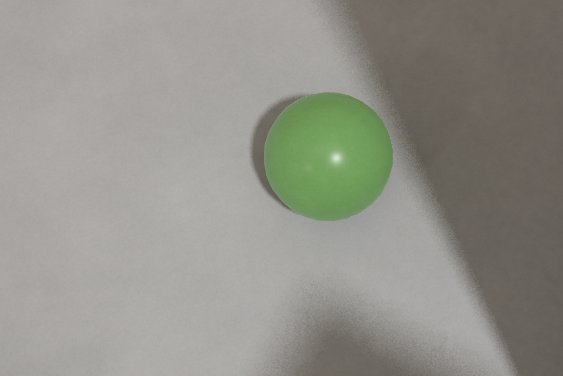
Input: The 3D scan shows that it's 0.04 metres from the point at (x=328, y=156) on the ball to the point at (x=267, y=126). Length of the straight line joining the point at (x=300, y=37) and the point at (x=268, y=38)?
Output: approx. 0.009 metres
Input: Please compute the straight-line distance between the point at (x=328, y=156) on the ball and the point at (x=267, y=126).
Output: 0.04 metres
